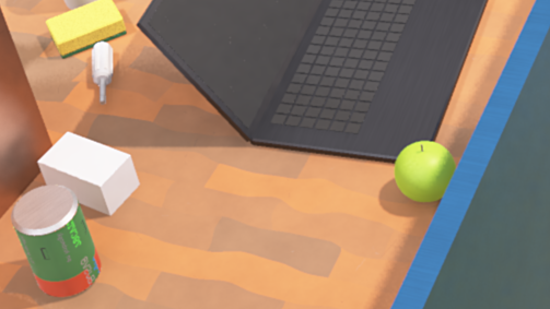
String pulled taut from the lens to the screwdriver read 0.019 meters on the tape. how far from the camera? About 1.78 meters, going by the photo. Is 0.019 meters a typo?
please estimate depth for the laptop Around 1.78 meters
